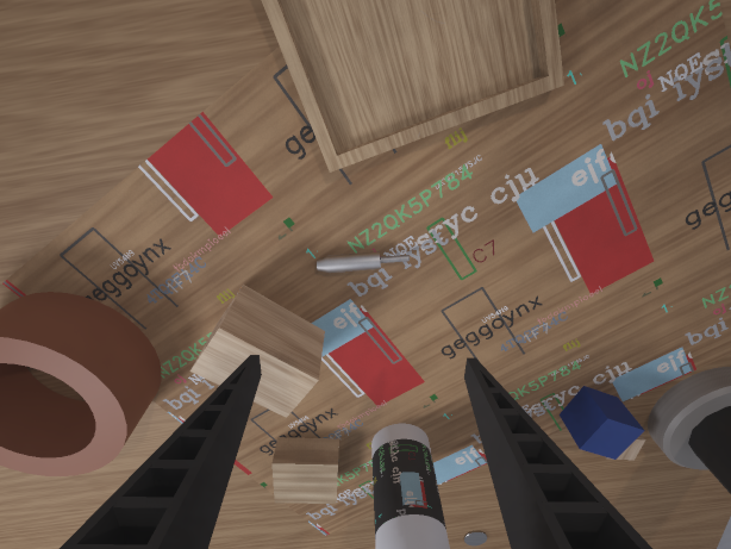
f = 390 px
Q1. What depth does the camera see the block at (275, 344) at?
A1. 225 mm

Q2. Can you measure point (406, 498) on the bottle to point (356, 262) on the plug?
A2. 156 mm

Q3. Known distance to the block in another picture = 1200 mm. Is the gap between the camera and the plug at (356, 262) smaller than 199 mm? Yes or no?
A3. no

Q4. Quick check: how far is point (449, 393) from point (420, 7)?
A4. 244 mm

